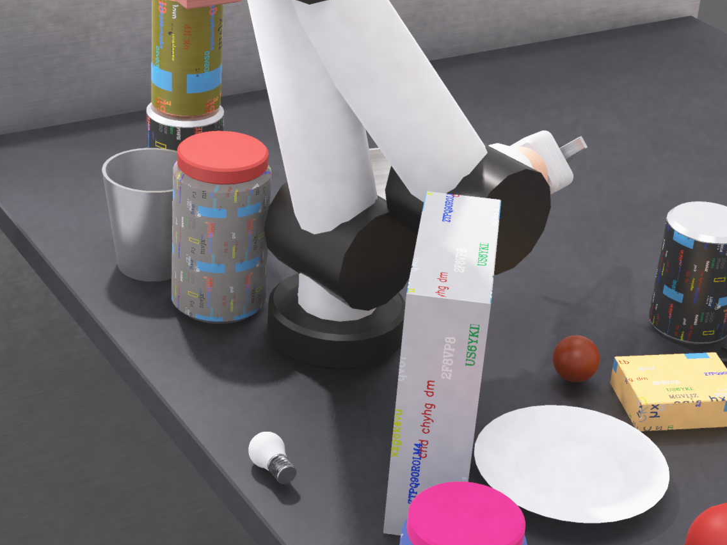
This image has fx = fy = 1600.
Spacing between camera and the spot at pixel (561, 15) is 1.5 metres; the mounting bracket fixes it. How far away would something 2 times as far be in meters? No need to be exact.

3

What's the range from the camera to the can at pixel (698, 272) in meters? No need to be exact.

1

